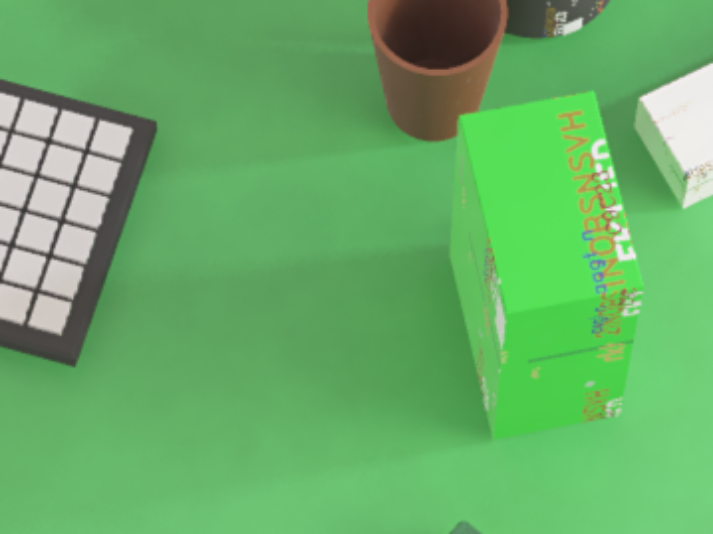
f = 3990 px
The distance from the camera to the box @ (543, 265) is 5.7 ft.
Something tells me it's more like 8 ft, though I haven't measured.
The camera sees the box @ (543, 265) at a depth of 5.7 ft.
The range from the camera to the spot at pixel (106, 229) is 6.3 ft.
